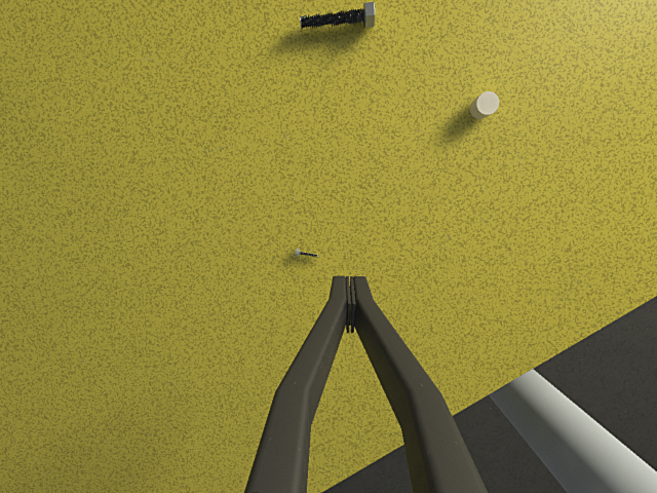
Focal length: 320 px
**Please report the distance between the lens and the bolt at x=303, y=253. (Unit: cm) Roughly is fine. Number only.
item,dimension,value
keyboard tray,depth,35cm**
28

